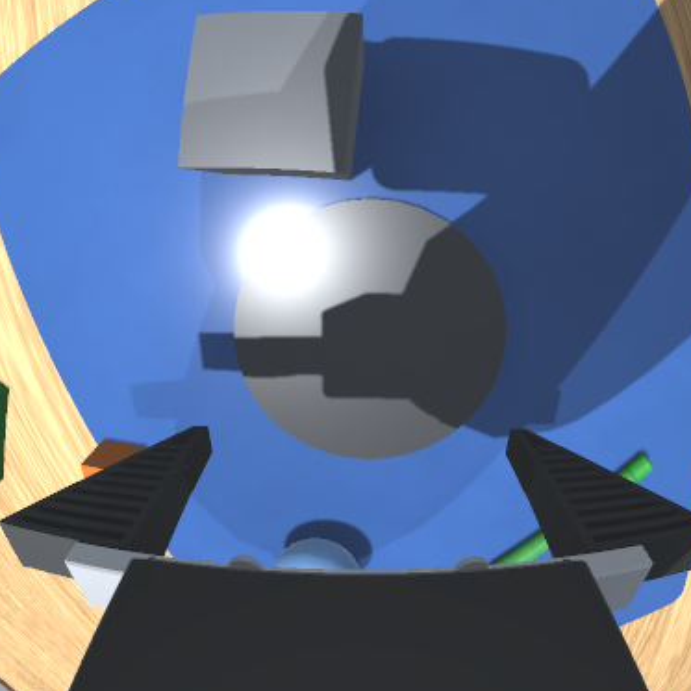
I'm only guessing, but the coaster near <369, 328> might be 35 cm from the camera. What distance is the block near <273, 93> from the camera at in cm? Somewhere near 9.2 cm.
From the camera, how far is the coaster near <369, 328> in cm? About 14.8 cm from the camera.
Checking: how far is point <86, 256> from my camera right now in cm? 14.8 cm, roughly.
